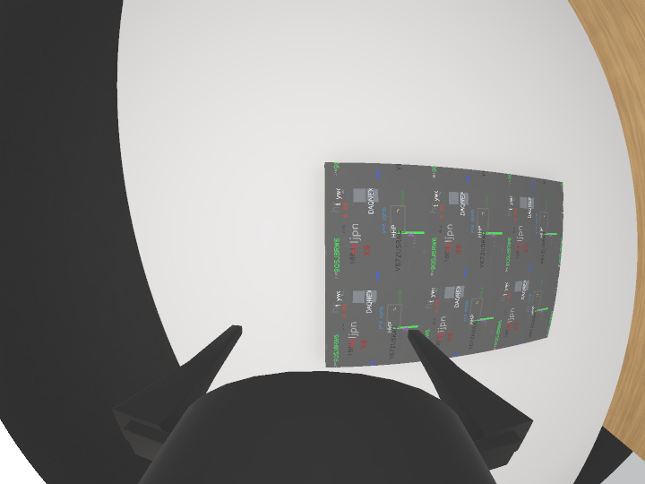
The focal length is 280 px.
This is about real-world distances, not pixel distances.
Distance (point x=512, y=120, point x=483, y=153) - 5 cm
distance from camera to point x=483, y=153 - 18.5 cm
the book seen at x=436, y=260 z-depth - 18.4 cm
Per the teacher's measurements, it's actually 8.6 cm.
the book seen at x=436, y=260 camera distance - 8.6 cm
